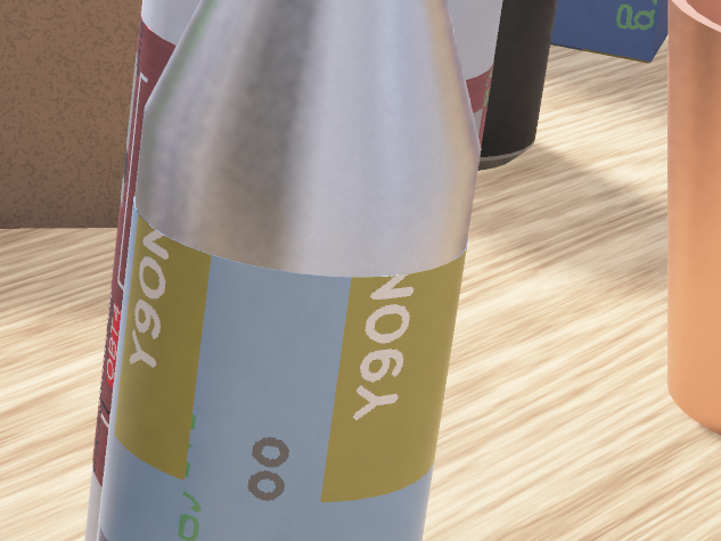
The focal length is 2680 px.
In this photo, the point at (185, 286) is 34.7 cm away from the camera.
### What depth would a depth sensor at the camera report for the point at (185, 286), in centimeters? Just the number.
34.7

